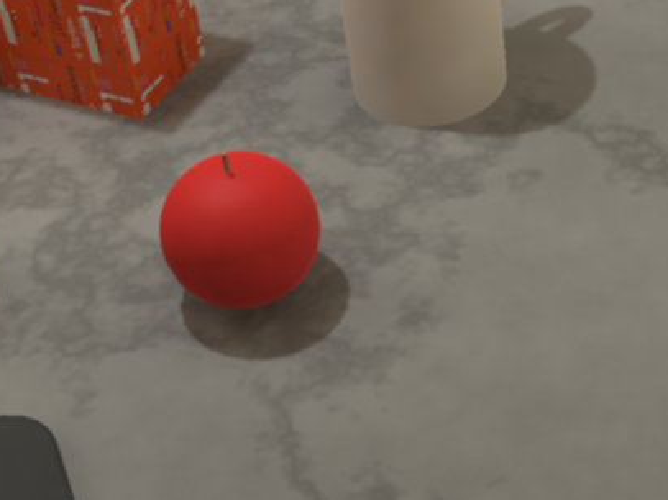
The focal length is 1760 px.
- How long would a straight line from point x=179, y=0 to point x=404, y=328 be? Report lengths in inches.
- roughly 9.4 in
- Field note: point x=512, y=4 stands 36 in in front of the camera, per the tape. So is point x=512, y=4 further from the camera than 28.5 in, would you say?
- yes
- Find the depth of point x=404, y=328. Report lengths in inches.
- roughly 29.1 in
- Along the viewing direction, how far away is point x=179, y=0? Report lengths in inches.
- roughly 34.7 in
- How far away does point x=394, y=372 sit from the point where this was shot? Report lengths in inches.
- roughly 28.4 in
